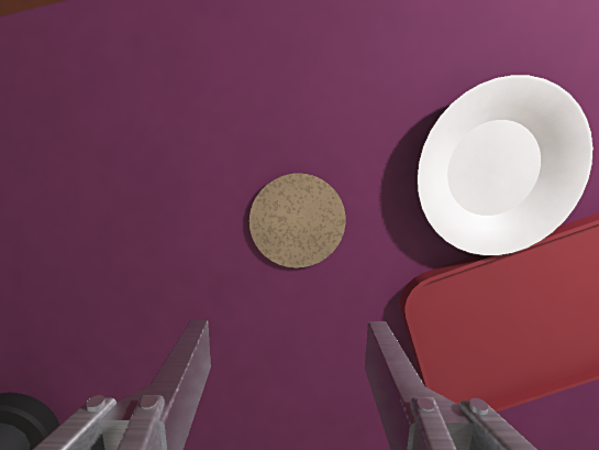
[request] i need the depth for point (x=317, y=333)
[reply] 350 mm
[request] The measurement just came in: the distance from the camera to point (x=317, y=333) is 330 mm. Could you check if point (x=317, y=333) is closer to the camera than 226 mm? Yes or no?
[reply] no
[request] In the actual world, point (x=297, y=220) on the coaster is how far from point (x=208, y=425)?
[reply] 234 mm
